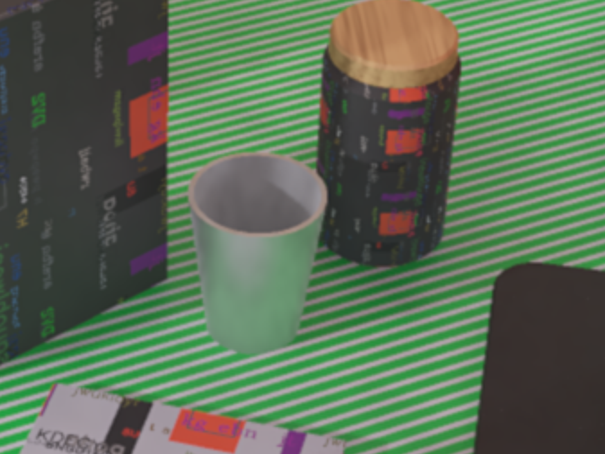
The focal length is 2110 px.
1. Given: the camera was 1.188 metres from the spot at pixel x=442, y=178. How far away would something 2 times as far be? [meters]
2.376
